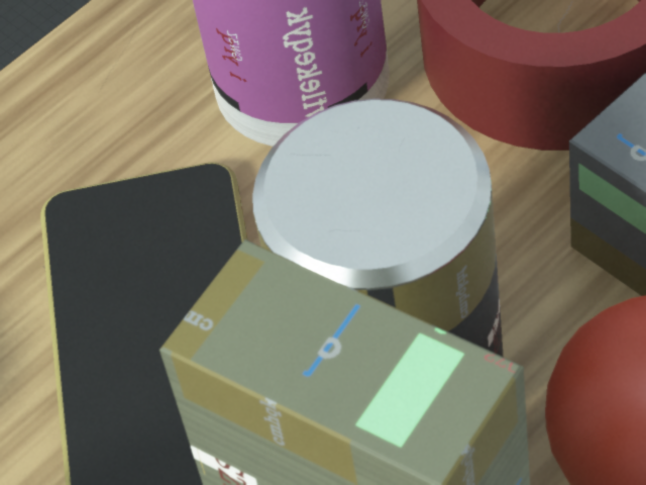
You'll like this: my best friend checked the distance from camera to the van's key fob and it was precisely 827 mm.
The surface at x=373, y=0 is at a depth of 729 mm.
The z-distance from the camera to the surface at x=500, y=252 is 721 mm.
